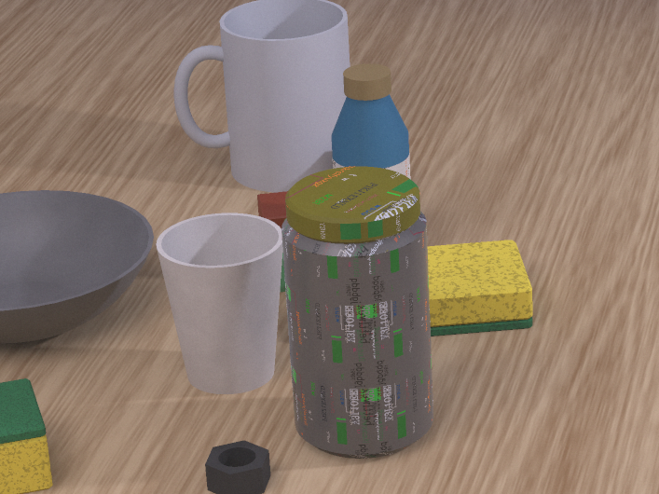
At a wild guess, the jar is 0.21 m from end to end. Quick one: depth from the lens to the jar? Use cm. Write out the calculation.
Actual span ≈ 16.2 cm
Edge pixels: (351, 167), (363, 458)
Span in the image = √((363 - 351)² + (458 - 167)²) = 291 px
Focal length ≈ 2270 px
Depth = focal length × actual span / span in the image = 2270 × 16.2 / 291 = 126.4 cm
